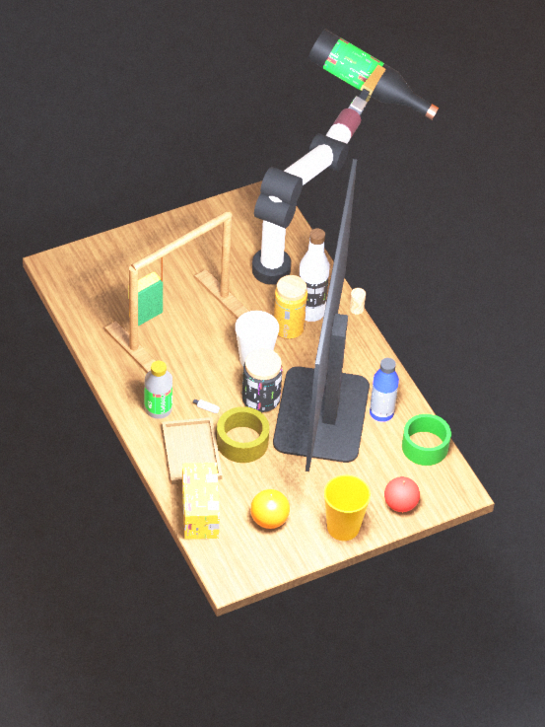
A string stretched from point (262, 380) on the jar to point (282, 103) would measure 2.07 meters.
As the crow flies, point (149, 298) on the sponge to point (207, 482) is 0.43 meters.
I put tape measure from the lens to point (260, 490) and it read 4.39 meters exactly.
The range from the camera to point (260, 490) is 4.39 meters.
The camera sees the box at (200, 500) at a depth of 4.27 meters.
